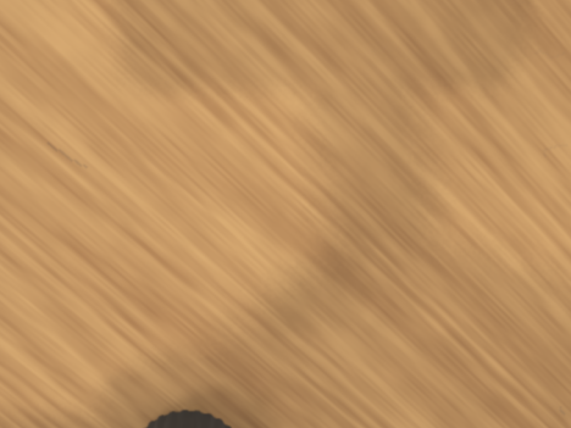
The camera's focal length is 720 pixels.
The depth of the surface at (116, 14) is 4.9 in.
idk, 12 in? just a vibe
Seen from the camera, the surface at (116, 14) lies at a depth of 4.9 in.
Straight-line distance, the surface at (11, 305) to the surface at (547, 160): 4 in.
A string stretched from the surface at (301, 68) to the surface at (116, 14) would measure 1.3 in.
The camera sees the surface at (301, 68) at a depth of 5 in.
